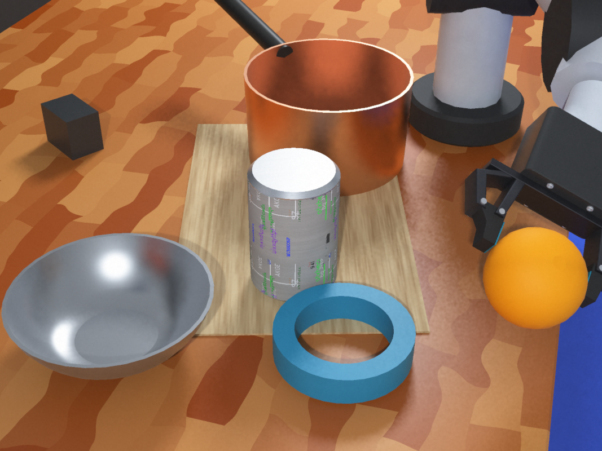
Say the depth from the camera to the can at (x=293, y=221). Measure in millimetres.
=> 653 mm
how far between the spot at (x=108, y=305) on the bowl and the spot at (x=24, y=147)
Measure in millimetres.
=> 299 mm
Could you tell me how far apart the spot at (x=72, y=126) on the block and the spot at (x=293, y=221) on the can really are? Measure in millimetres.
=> 332 mm
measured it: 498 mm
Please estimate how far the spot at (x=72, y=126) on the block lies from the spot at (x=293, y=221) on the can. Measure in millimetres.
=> 498 mm
